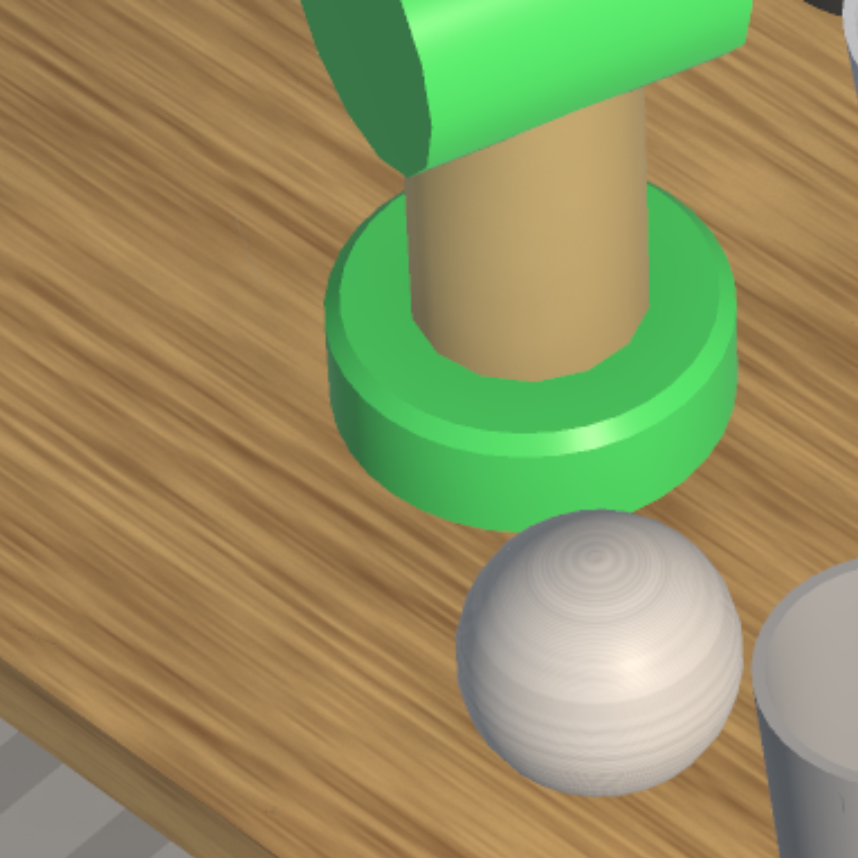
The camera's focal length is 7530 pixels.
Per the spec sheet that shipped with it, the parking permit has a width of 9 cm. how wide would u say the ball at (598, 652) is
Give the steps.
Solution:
Distance from the camera ~ 172.9 cm
Opposite edges: (457, 653), (742, 653)
Size in pixels = 742 - 457 = 285 px
True size = distance from the camera * size in pixels / focal length = 172.9 * 285 / 7530 = 6.5 cm
